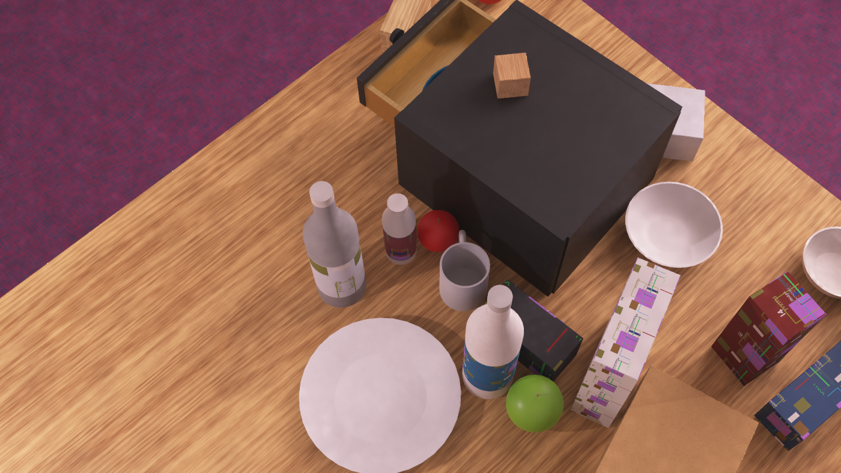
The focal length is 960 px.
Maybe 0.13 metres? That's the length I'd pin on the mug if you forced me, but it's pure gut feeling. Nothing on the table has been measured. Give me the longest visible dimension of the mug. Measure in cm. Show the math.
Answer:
Depth ~ 144.0 cm
Edges: (464, 231), (464, 311)
Size in the image = 311 - 231 = 80 px
Real size = depth * size in the image / focal length = 144.0 * 80 / 960 = 12.0 cm
